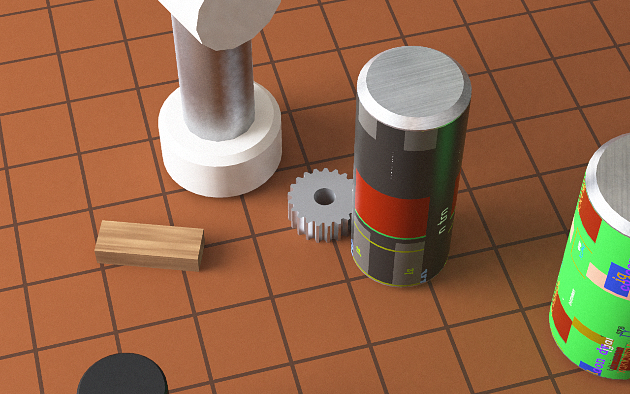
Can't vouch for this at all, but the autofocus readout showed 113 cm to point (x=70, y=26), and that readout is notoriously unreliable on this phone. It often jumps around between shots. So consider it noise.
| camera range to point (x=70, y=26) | 81 cm. |
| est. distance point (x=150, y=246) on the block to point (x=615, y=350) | 25 cm. |
